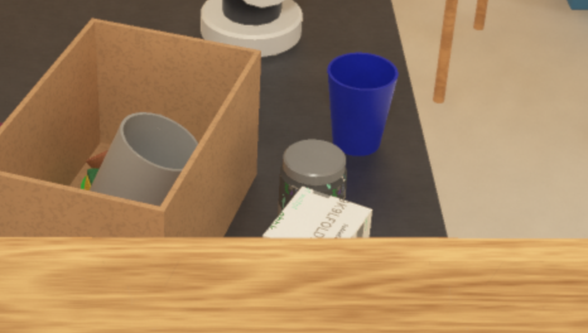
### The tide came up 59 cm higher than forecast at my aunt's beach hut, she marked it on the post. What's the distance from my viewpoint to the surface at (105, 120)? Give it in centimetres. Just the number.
153.2

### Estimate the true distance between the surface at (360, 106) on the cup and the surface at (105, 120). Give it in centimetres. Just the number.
30.1

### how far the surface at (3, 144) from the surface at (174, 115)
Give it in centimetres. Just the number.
26.6

